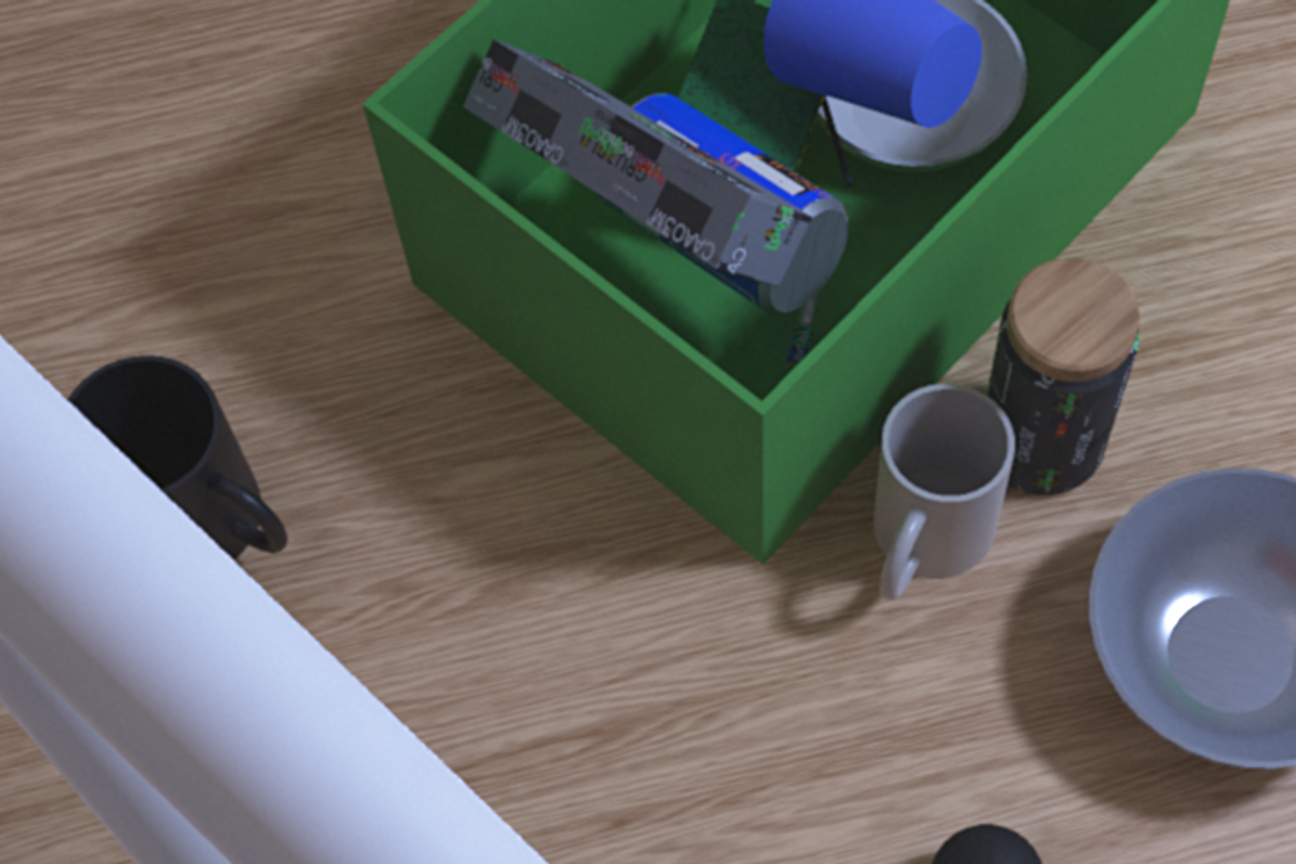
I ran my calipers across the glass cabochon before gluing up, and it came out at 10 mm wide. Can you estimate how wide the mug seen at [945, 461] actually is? 62 mm
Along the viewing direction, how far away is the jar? 1052 mm
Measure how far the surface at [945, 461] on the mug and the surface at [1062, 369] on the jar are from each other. 131 mm
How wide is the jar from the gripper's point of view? 65 mm
